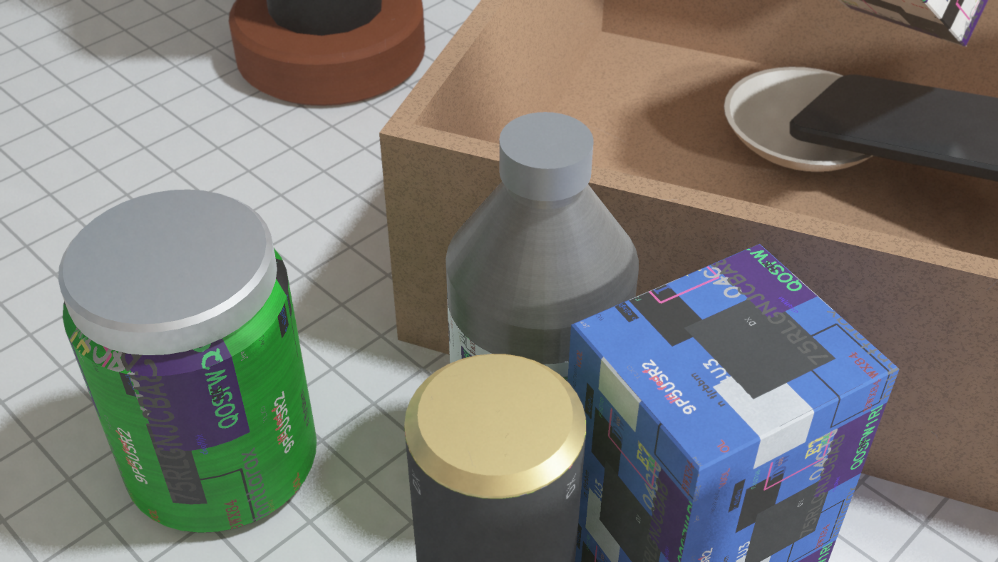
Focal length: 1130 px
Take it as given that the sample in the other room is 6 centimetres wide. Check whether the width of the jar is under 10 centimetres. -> Yes
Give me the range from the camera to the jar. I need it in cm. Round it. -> 38
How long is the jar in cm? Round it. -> 13
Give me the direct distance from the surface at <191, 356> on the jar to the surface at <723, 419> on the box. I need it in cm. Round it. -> 18
